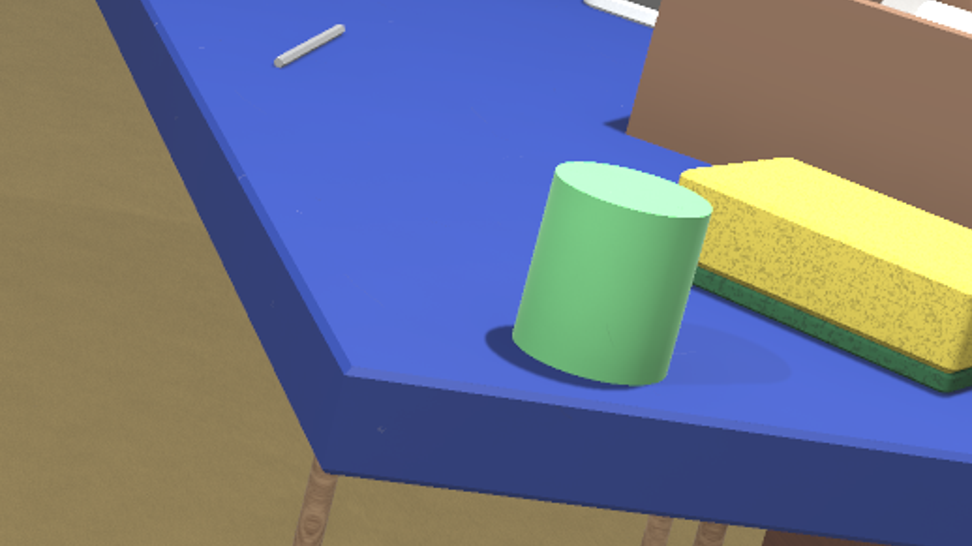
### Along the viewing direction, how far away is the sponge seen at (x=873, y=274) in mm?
approximately 810 mm

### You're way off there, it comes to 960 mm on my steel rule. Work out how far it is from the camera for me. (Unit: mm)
960 mm

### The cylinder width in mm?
approximately 51 mm

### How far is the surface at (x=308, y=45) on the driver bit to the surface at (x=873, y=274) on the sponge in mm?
approximately 344 mm

